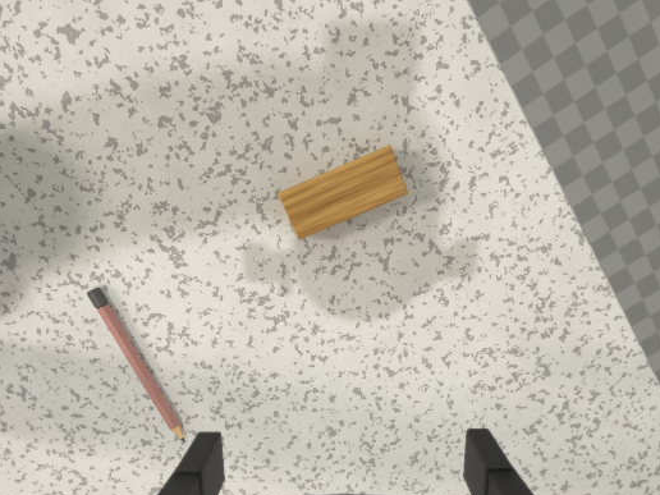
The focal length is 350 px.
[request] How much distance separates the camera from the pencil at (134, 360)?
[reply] 23.1 cm
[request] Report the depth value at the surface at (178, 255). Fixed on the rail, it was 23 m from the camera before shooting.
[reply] 23 m can't be right. It looks like about 22.6 cm.
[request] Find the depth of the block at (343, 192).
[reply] 20.2 cm
